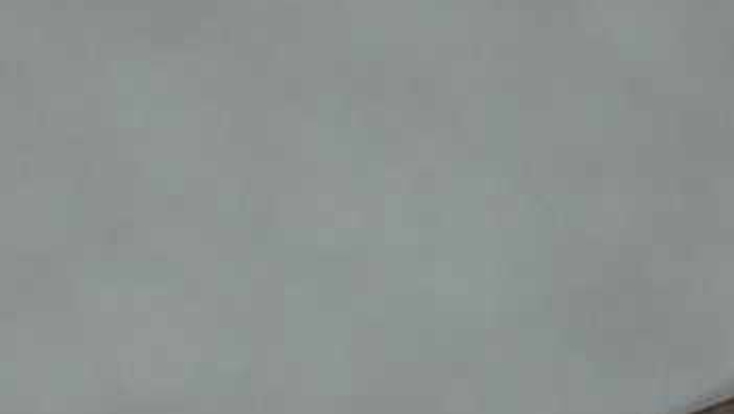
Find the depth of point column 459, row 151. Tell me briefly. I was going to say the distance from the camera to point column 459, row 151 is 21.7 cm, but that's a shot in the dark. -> About 29.7 cm.
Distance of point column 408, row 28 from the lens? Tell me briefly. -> Maybe 28.7 cm.
